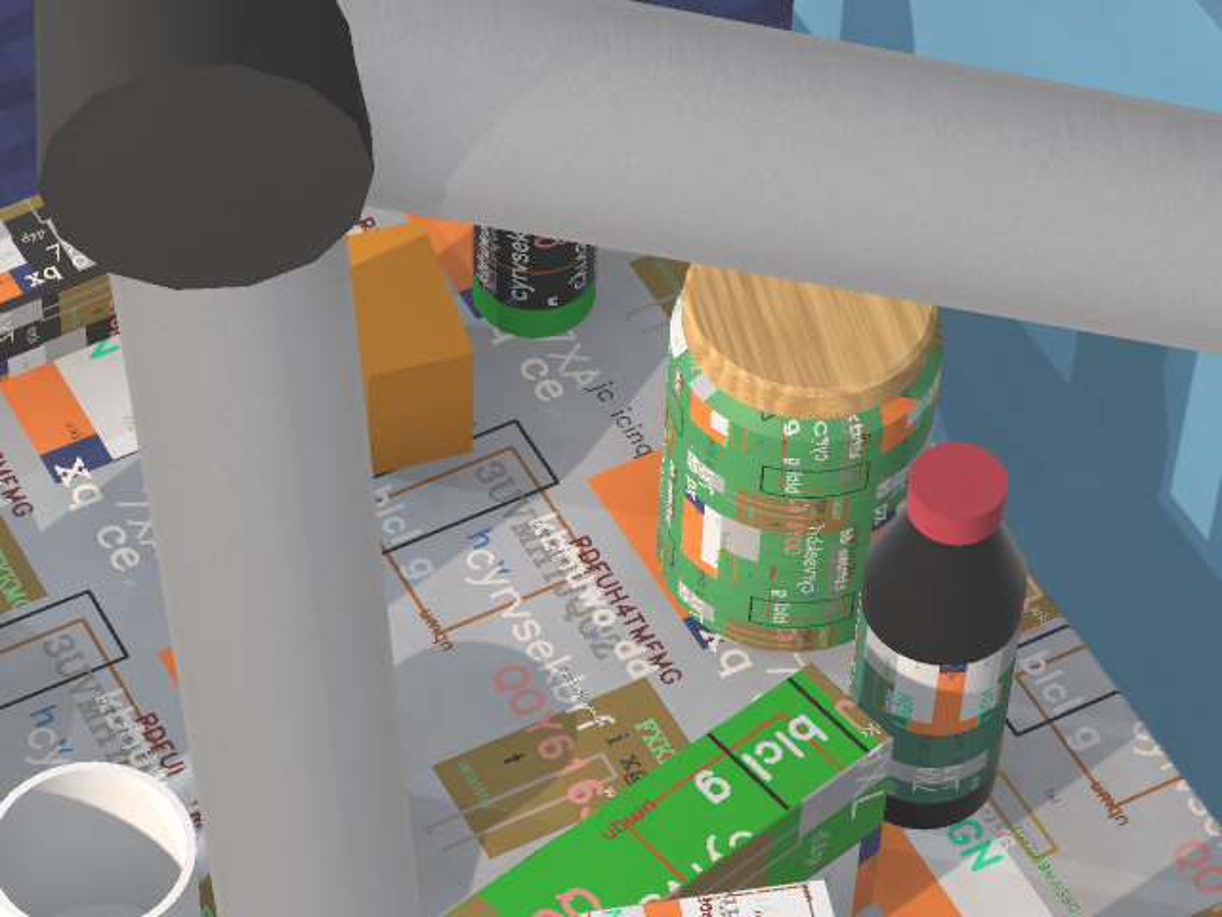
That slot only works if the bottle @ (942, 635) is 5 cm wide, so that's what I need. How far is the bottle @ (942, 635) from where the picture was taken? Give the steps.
Physical size ≈ 5.0 cm
Edges: (858, 625), (1017, 646)
Size in pixels = sqrt((1017 - 858)^2 + (646 - 625)^2) = 160 px
Focal length ≈ 4850 px
Distance from the camera = focal length * physical size / size in pixels = 4850 * 5.0 / 160 = 151.6 cm
